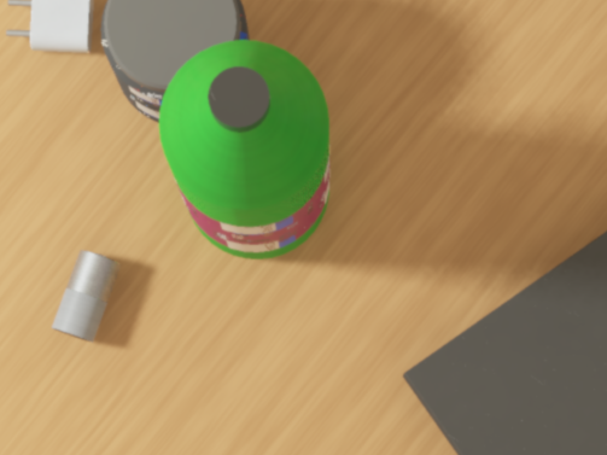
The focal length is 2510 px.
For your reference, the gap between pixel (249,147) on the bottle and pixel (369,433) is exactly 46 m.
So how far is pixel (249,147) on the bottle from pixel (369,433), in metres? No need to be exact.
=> I think there's been a mix-up: it looks like 0.3 m, not 46 m.
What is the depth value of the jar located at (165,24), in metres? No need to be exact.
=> 1.4 m.
